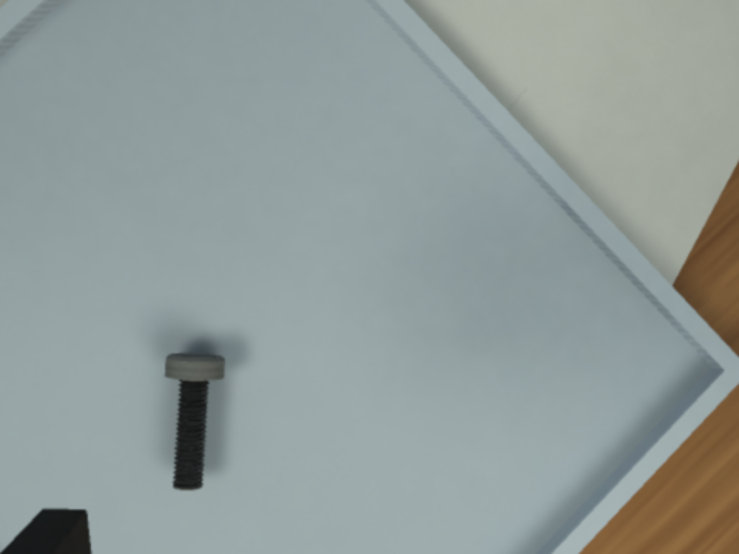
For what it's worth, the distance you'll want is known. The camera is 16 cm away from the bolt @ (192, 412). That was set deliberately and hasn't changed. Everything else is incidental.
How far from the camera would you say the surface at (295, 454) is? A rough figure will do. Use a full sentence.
The surface at (295, 454) sits 17 cm from the camera.
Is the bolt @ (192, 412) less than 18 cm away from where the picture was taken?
Yes.
